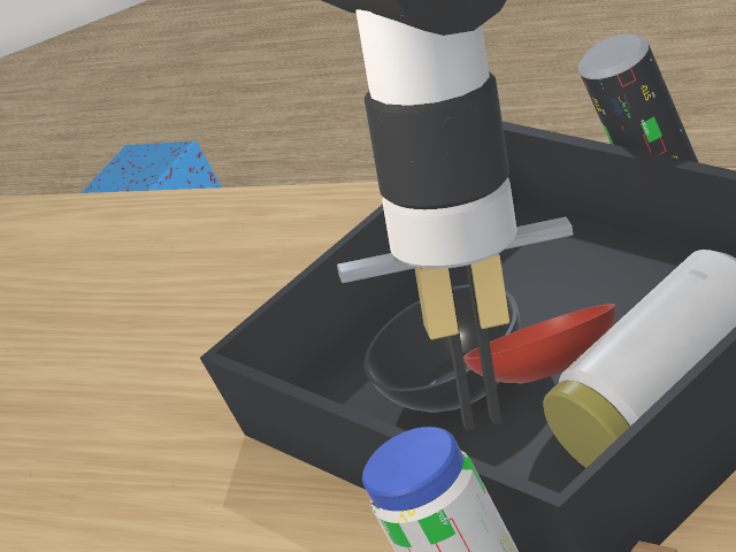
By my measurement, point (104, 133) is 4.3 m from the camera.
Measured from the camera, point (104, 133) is 4.3 m away.
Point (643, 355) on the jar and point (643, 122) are 0.26 m apart.
